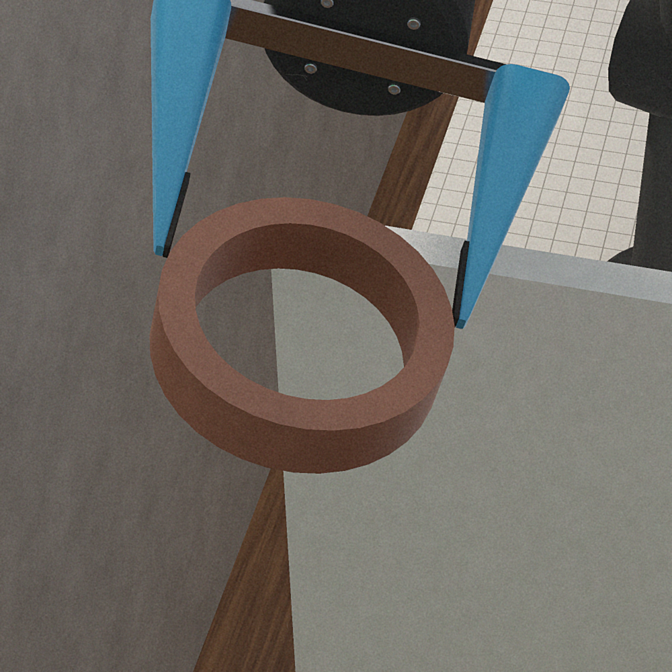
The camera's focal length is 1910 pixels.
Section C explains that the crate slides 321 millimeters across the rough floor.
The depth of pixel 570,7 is 1323 millimeters.
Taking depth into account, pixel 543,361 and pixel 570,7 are 519 millimeters apart.
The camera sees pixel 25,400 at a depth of 1238 millimeters.
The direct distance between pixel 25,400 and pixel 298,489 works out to 319 millimeters.
